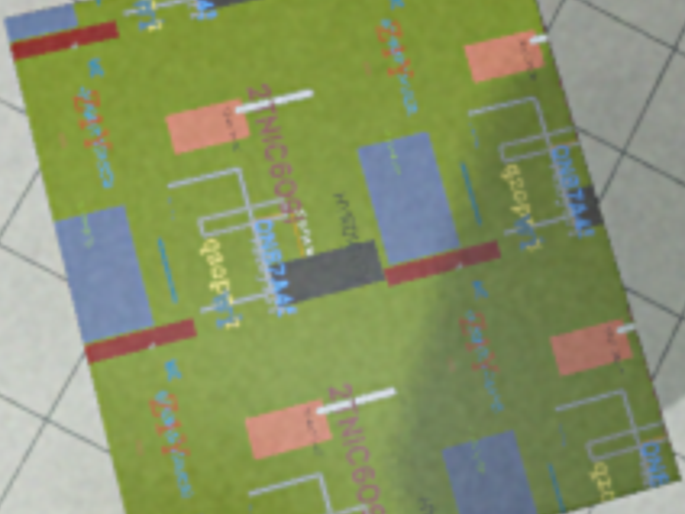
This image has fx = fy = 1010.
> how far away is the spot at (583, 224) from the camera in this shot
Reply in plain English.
The distance between the lens and the spot at (583, 224) is 7.6 inches.
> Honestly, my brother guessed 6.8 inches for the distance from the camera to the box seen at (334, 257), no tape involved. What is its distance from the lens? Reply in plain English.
The camera sees the box seen at (334, 257) at a depth of 7.4 inches.
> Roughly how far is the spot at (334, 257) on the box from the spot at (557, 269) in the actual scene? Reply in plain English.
Measured point to point, the spot at (334, 257) on the box and the spot at (557, 269) are 1.7 inches apart.
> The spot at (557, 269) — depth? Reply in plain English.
The camera depth at the spot at (557, 269) is 7.5 inches.
